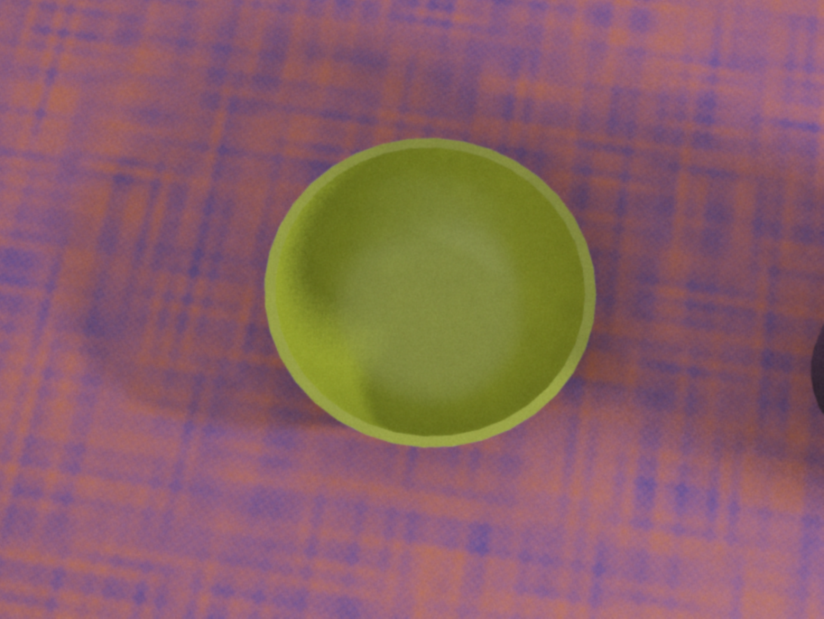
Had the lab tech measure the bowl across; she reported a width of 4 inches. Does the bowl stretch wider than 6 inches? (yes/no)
no

